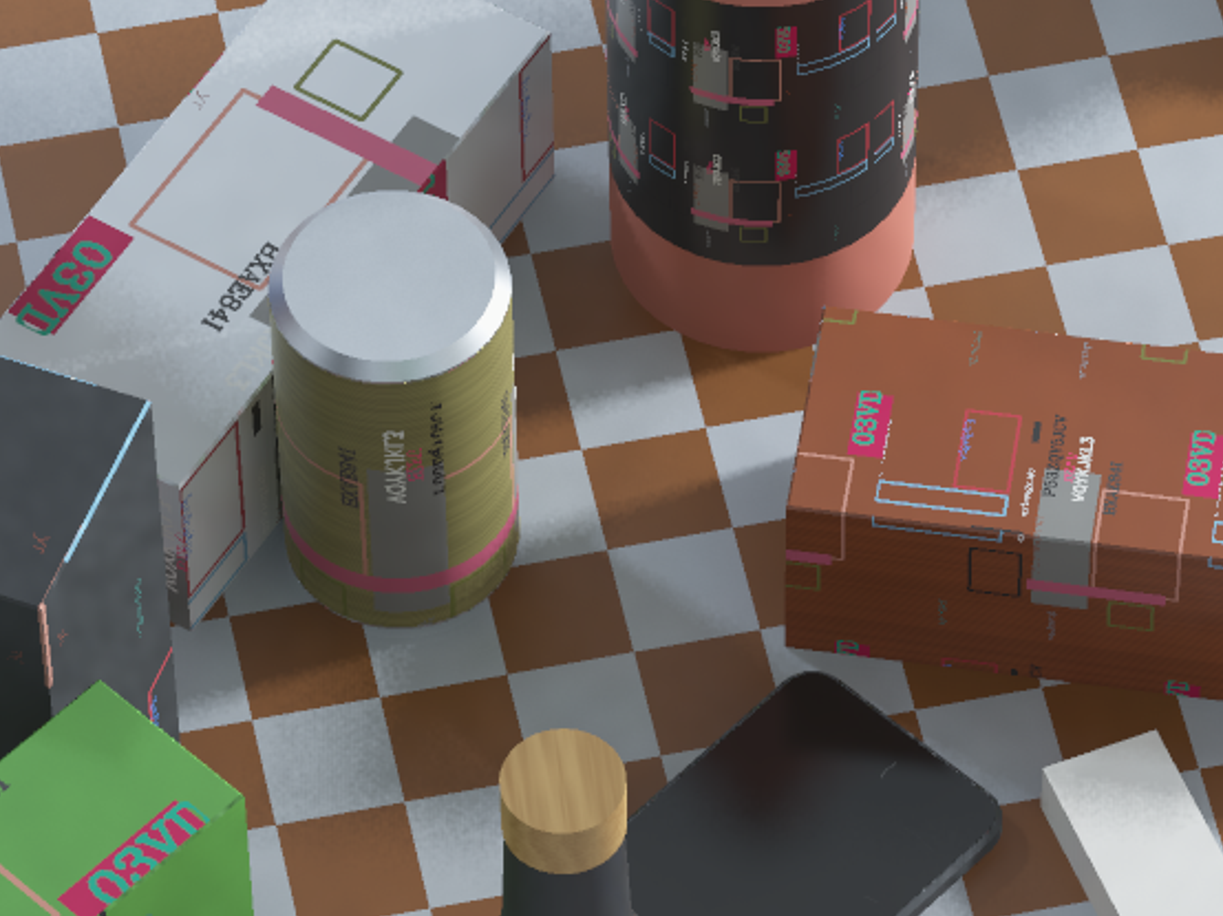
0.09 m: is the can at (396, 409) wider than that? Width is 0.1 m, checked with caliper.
yes
